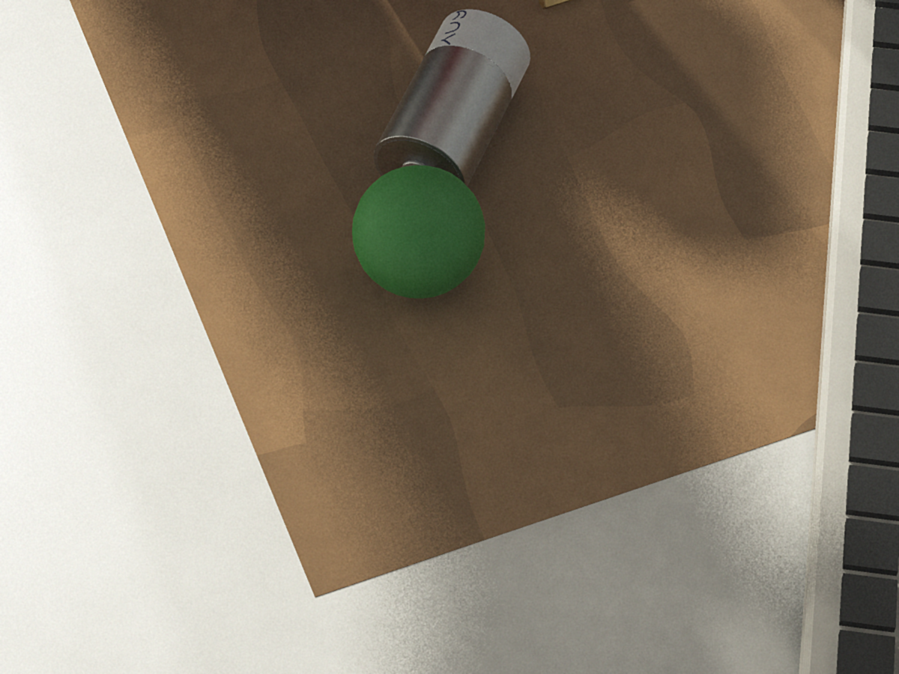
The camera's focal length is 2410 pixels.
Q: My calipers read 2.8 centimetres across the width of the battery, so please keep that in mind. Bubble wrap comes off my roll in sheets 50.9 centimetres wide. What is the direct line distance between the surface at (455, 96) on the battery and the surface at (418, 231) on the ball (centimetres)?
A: 5.4 centimetres.
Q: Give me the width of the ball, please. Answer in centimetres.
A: 3.6 centimetres.
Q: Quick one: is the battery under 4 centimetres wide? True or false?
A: True.
